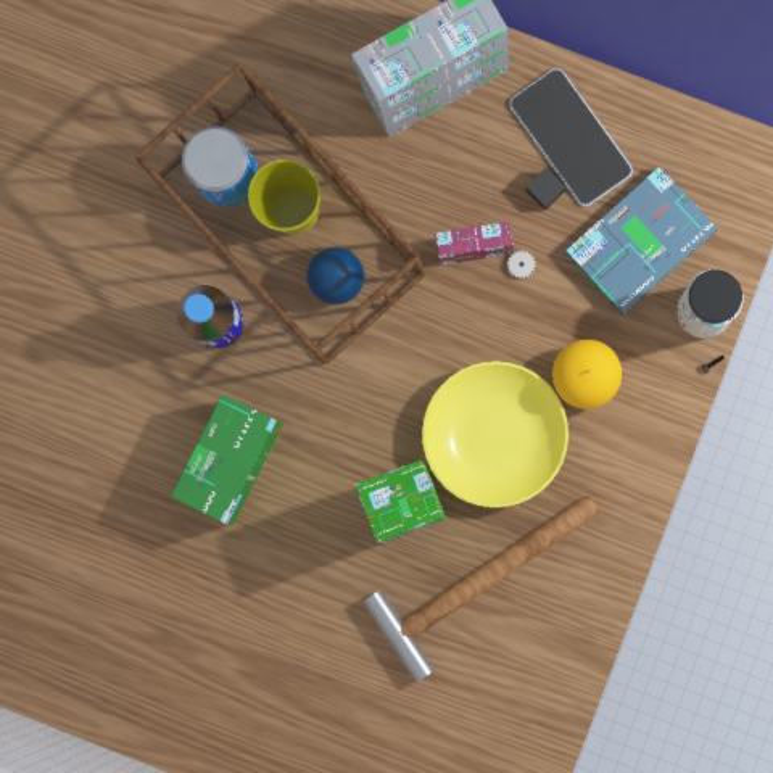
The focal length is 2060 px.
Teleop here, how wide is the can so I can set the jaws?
About 0.07 meters

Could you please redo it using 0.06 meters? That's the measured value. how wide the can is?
0.06 meters

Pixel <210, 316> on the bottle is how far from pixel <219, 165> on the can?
About 0.15 meters

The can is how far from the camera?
About 1.97 meters

